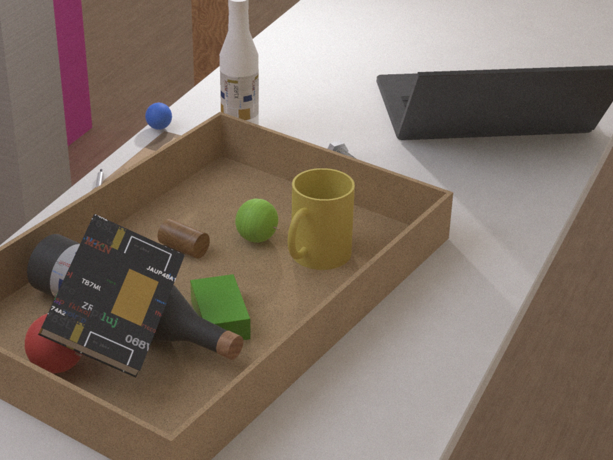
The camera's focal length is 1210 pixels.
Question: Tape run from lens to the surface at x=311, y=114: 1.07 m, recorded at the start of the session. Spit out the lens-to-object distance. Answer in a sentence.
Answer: It's 1.07 m away.

